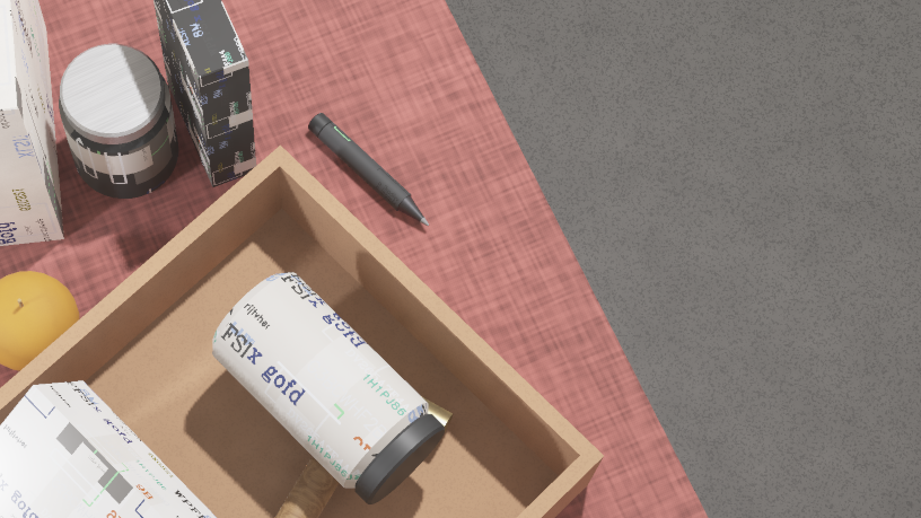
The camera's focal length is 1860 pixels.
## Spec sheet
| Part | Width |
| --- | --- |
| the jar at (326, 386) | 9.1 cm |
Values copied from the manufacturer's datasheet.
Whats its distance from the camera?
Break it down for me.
True span ≈ 9.1 cm (given)
Edges: (285, 427), (367, 345)
Span in pixels = √((367 - 285)² + (427 - 345)²) = 116 px
Depth = focal length · true span / span in pixels = 1860 · 9.1 / 116 = 145.9 cm
